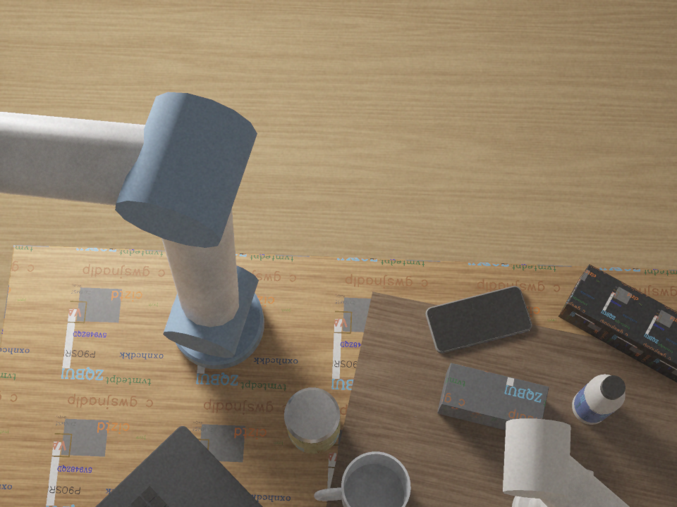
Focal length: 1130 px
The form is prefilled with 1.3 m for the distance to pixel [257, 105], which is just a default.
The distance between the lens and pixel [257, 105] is 2.5 m.
